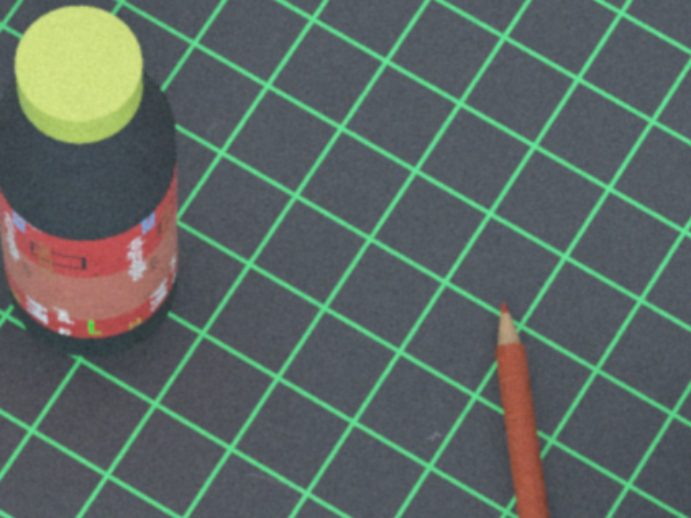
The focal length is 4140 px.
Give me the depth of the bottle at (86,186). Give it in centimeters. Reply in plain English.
Roughly 100.6 centimetres.
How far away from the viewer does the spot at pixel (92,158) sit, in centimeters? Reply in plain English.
It's 99.9 centimetres away.
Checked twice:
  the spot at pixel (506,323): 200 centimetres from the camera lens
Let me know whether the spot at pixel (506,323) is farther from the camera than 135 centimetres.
Yep
